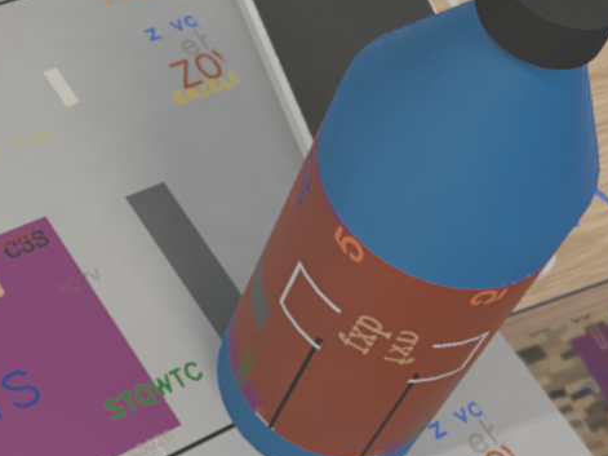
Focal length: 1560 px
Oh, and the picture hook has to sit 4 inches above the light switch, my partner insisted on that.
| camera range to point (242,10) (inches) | 21.1 |
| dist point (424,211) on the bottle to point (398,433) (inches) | 4 |
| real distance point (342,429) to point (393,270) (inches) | 2.9 |
